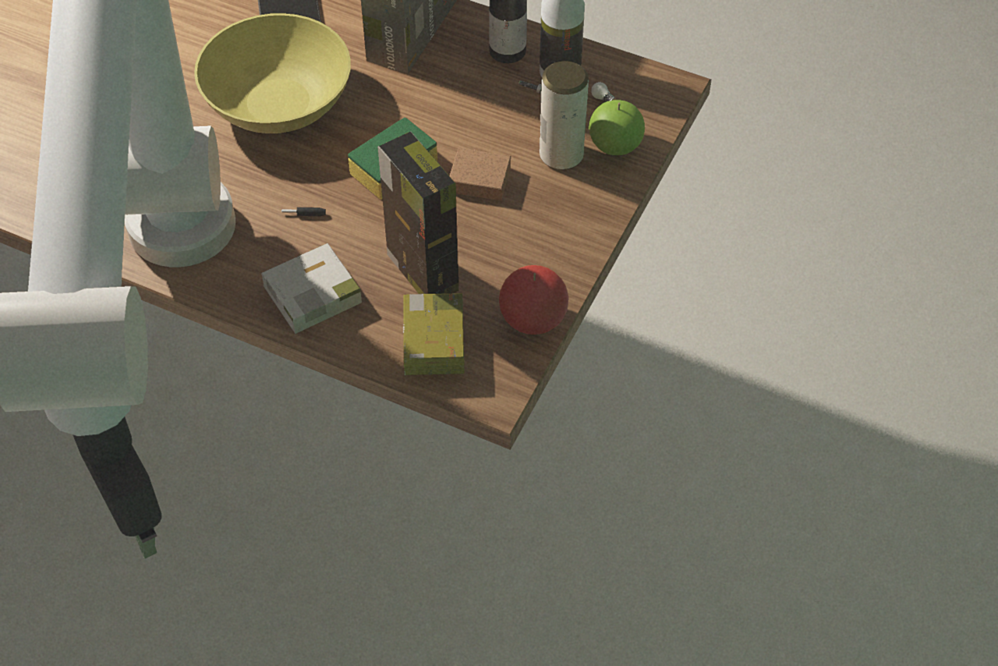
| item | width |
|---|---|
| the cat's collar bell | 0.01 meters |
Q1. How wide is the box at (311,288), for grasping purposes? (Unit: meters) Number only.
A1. 0.09

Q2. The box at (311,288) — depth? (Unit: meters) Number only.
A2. 1.73

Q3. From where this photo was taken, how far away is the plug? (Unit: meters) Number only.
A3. 1.82

